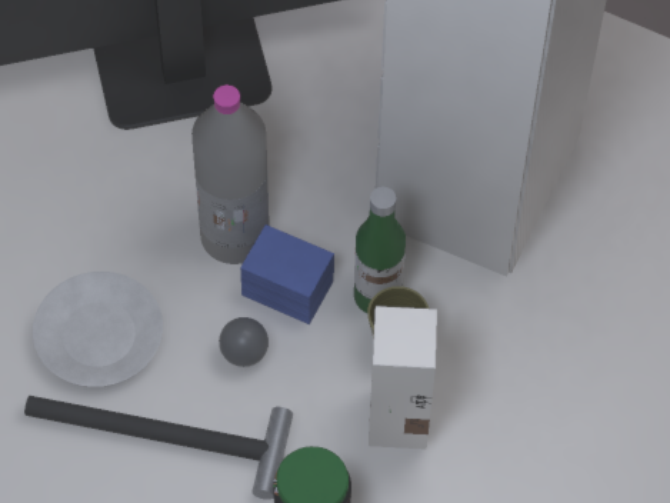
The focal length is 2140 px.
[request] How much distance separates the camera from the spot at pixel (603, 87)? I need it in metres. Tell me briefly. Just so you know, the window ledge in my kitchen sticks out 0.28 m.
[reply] About 2.84 m from the camera.
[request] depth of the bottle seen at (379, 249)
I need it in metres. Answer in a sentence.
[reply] It's roughly 2.53 m from the lens.
